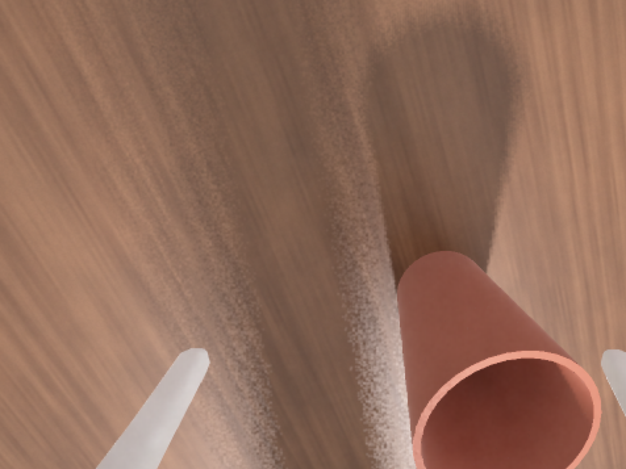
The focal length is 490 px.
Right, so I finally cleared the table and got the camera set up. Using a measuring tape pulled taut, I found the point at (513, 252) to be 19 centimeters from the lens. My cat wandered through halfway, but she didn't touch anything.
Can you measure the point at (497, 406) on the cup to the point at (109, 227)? about 14.8 centimeters
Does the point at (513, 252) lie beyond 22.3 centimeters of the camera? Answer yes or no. no
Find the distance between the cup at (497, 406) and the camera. about 15.9 centimeters
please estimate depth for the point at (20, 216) about 18.7 centimeters
